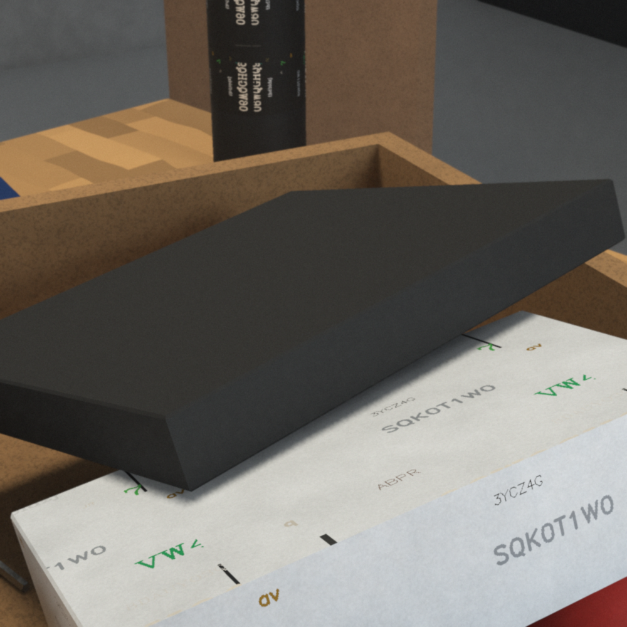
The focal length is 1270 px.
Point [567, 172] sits 318 centimeters from the camera.
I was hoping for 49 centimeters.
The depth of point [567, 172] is 318 centimeters.
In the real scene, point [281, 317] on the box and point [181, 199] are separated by 22 centimeters, point to point.
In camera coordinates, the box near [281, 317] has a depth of 38 centimeters.
